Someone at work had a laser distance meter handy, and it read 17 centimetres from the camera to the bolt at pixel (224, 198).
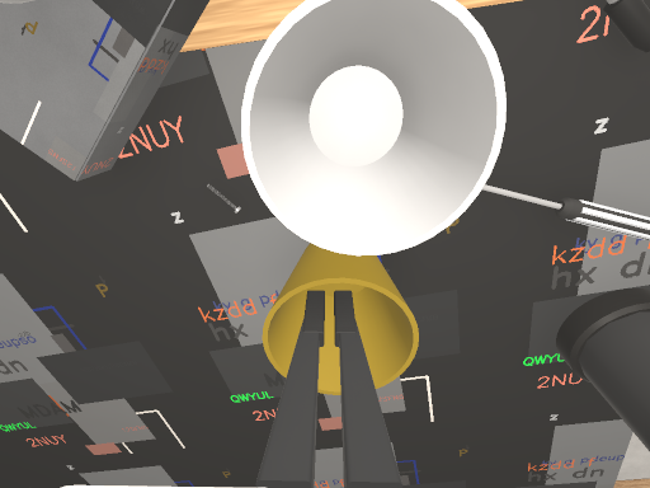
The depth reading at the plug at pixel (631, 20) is 12.3 centimetres.
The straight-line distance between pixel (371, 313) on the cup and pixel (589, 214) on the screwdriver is 12.5 centimetres.
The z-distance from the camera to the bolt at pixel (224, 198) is 17 centimetres.
